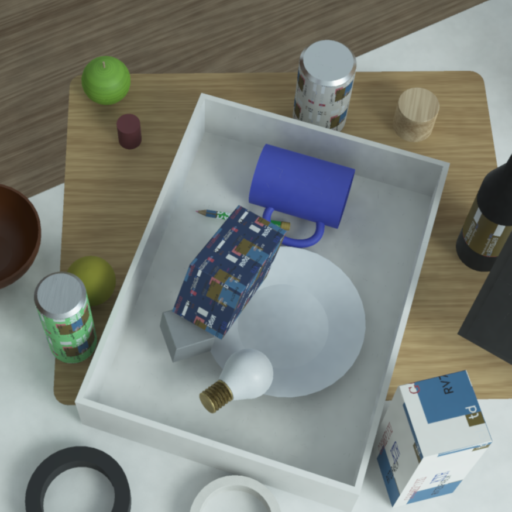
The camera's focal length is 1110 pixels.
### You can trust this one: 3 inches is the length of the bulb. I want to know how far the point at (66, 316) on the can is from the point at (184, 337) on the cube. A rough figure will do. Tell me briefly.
5 inches

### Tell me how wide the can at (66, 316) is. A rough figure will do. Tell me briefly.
2 inches

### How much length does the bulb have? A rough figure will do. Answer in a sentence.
I'll go with the given 3 inches.

